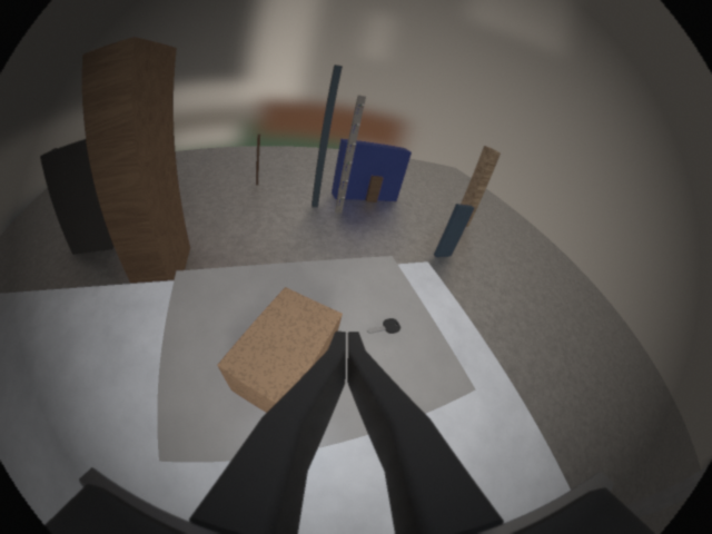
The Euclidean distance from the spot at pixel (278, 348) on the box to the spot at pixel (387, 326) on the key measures 0.168 metres.
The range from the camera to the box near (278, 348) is 0.215 metres.
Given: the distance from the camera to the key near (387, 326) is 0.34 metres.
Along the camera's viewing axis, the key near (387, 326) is 0.34 metres out.
